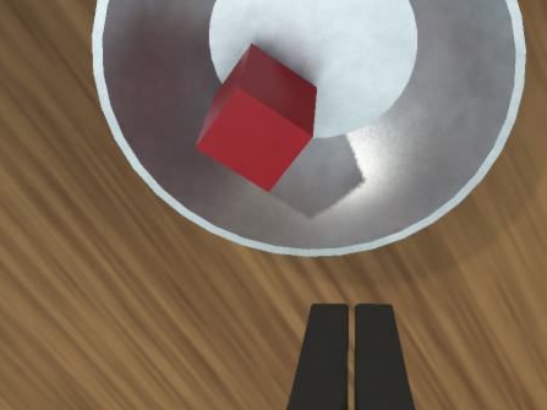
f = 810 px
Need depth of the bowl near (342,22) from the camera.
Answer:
about 272 mm
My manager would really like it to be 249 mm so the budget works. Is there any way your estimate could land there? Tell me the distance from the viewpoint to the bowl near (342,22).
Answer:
about 272 mm
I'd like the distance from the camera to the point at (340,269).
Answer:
about 330 mm
